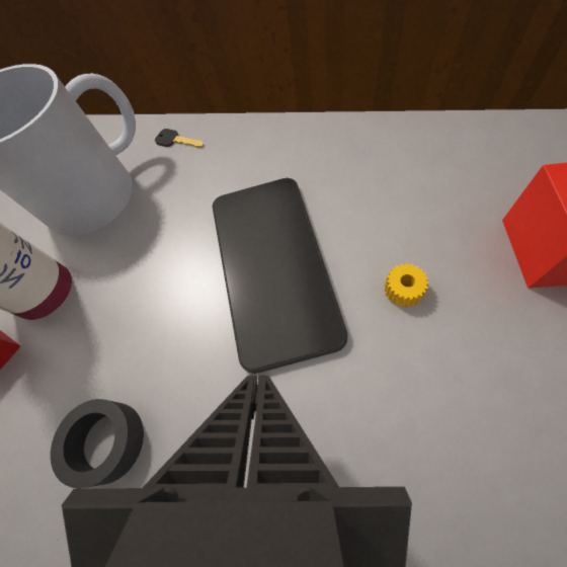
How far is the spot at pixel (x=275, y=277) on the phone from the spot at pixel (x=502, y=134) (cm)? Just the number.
22.9
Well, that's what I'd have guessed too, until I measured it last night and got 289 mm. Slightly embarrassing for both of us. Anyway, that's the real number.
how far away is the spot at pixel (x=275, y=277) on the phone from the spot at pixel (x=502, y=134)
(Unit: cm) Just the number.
28.9
